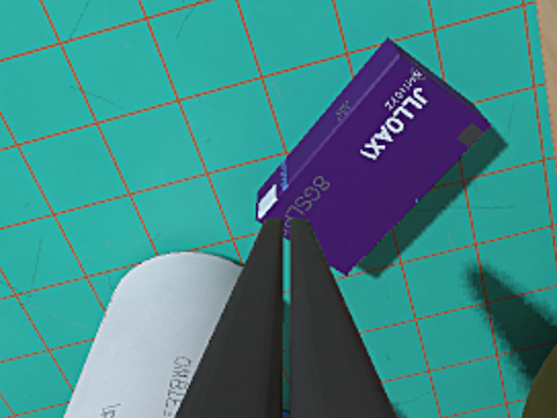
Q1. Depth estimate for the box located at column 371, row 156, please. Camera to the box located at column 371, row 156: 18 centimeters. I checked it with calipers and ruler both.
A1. 18 centimeters

